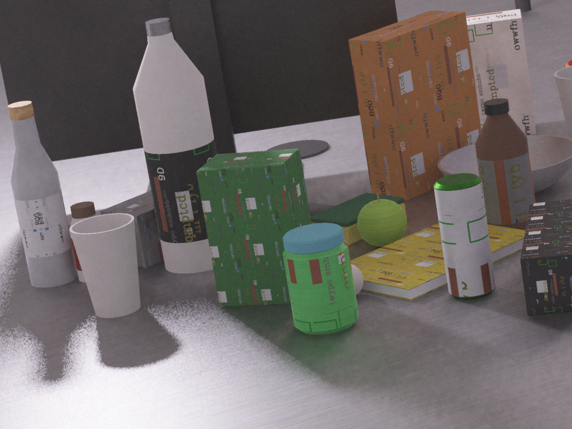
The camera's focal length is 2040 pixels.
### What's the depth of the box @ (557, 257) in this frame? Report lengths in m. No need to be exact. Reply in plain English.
The box @ (557, 257) sits 2.2 m from the camera.

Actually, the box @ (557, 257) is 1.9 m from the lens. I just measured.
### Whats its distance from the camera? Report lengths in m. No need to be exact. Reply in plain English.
The box @ (557, 257) is at a depth of 1.9 m.

